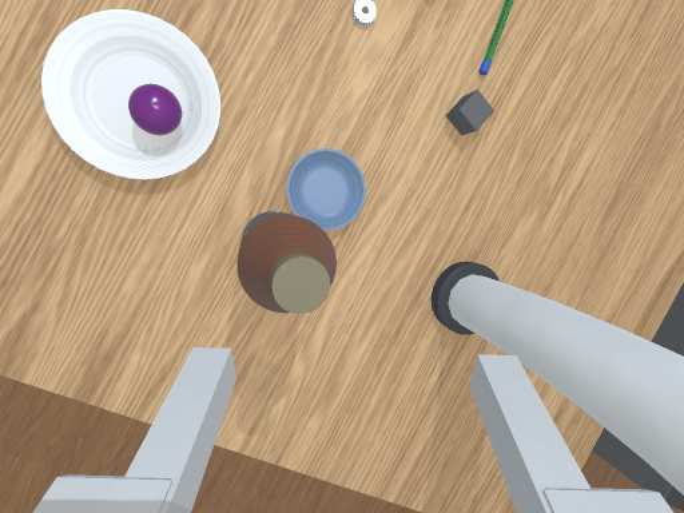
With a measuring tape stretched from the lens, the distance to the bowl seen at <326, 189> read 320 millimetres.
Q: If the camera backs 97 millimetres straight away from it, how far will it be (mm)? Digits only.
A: 417
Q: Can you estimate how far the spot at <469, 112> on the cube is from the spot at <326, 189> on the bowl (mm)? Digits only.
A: 143
